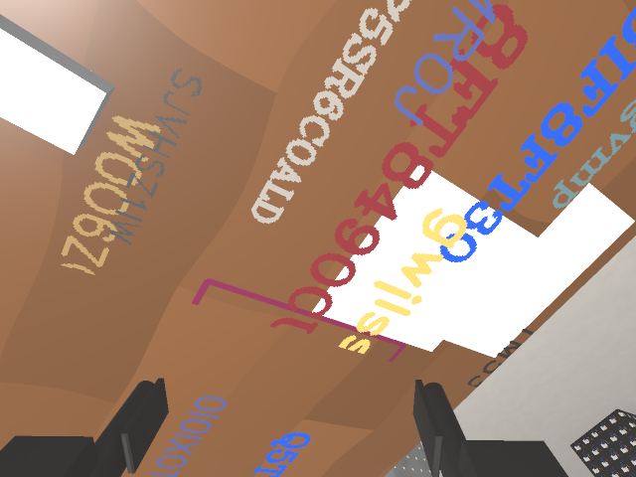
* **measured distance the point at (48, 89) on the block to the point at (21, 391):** 15 cm
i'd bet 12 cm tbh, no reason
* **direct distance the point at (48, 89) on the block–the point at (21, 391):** 15 cm
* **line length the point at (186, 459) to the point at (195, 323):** 12 cm
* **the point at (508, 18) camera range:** 14 cm
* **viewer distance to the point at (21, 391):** 18 cm
